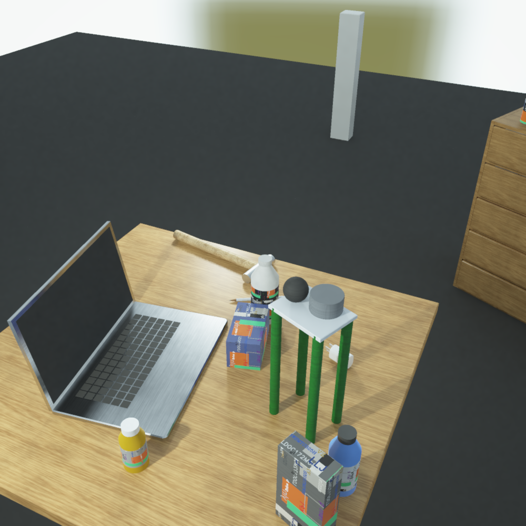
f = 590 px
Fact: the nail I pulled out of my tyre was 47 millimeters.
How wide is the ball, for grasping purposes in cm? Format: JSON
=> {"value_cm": 4.2}
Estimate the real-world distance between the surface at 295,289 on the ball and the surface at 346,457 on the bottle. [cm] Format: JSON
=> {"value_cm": 27.7}
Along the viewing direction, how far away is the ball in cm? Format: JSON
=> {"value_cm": 97}
